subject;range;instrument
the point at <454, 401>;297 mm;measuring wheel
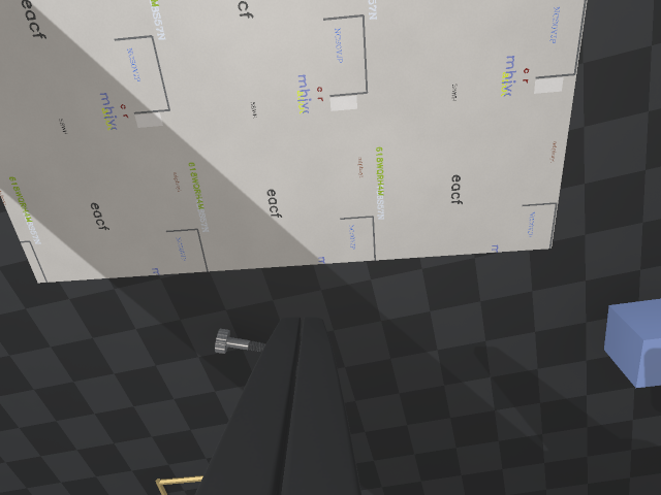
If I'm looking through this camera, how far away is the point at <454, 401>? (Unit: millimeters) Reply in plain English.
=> 297 mm.
